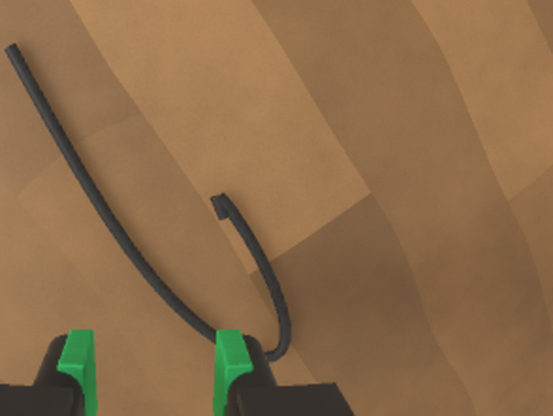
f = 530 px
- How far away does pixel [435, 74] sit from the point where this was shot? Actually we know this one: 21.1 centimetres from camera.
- 21.1 centimetres
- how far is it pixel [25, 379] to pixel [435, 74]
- 21.5 centimetres
